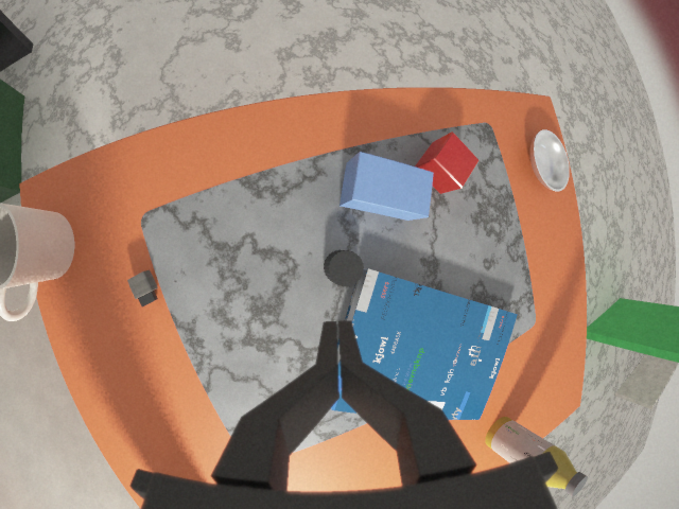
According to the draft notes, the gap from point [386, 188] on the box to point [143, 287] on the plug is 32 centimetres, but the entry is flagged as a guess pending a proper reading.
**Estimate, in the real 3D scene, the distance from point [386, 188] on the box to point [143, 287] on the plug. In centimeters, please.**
Roughly 23.3 cm in a straight line.

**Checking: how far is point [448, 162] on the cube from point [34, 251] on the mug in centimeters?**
Estimated: 38.3 cm.

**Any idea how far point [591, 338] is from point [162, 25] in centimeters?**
Around 286.1 cm.

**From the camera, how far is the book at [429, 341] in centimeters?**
I'd say 30.4 cm.

